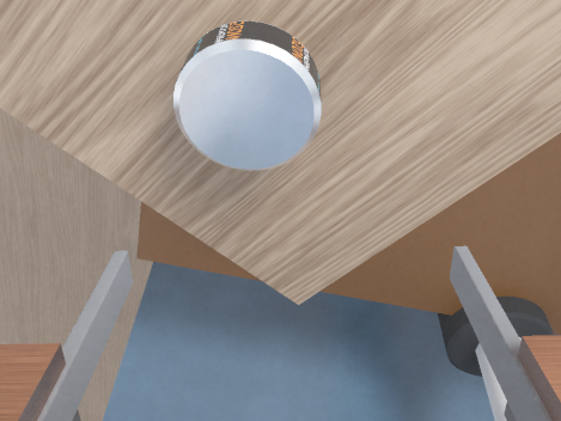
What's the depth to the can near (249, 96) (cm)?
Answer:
I'd say 29.8 cm.
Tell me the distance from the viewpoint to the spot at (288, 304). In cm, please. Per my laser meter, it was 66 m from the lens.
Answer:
I think there's been a mix-up: it looks like 65.8 cm, not 66 m.
